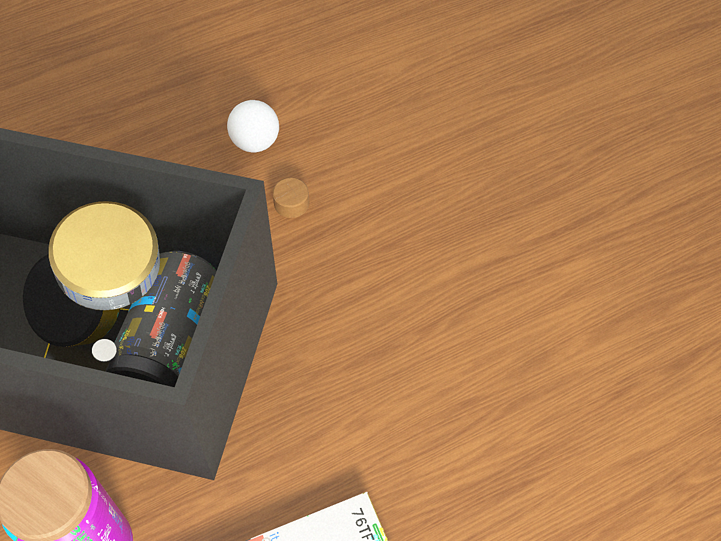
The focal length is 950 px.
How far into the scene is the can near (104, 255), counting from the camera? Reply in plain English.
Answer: About 754 mm.
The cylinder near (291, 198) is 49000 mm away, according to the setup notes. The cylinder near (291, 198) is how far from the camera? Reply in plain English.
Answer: 49000 mm can't be right. It looks like about 944 mm.
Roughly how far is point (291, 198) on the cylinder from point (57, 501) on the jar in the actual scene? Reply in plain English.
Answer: Roughly 394 mm in a straight line.
